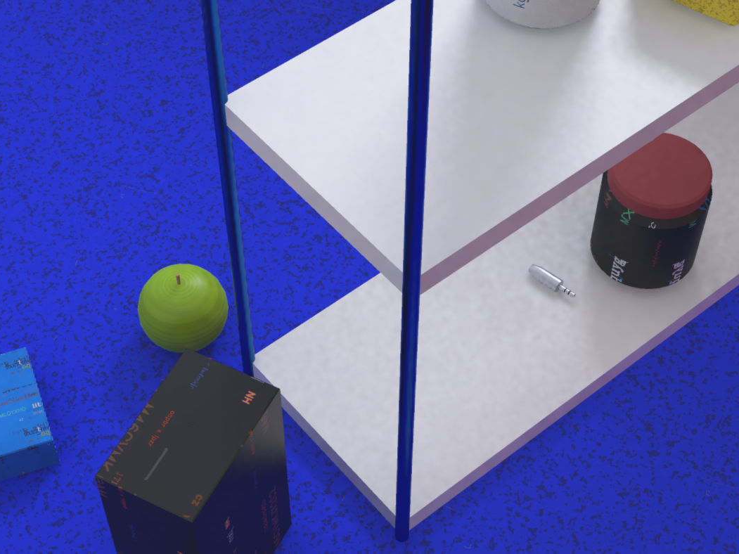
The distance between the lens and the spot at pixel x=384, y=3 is 51.8 inches.
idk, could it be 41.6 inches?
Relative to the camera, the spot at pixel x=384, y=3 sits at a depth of 51.8 inches.
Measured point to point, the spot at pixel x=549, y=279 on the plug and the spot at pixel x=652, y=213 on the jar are 3.9 inches apart.
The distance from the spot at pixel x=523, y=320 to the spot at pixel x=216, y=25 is 14.8 inches.
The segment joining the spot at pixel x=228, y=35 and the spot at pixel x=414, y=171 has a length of 24.7 inches.
